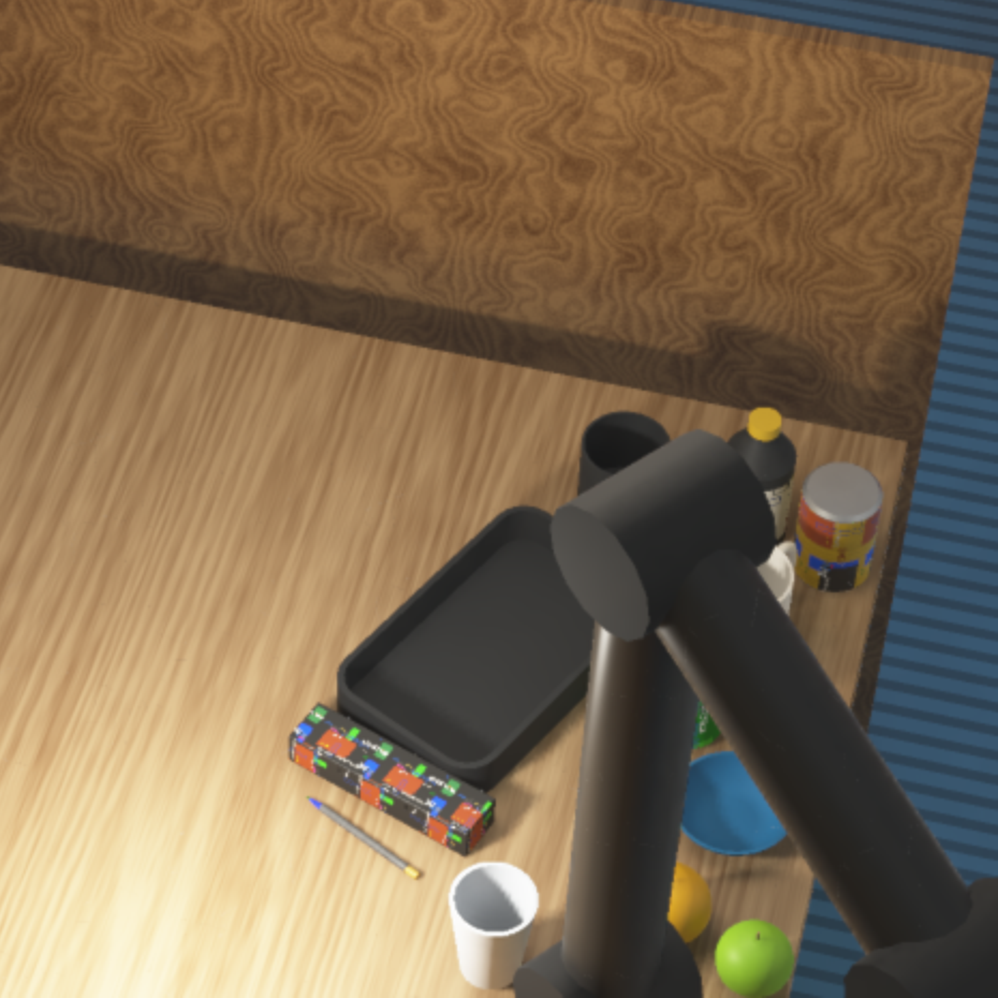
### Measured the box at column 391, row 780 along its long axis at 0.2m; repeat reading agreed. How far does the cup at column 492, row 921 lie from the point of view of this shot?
around 3.08m

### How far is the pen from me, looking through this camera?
around 3.16m

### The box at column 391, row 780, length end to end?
0.2m

